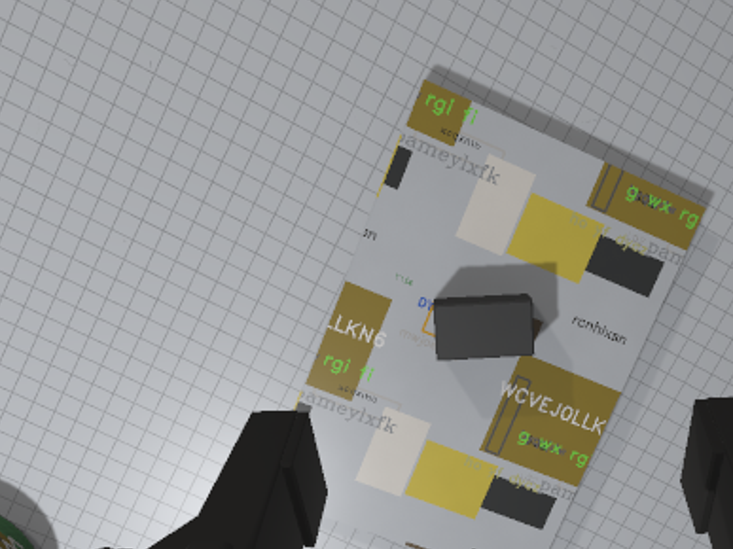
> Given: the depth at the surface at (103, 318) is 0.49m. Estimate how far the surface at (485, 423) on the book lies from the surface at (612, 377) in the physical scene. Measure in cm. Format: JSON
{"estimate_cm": 8.9}
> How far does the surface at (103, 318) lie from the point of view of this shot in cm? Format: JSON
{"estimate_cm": 49}
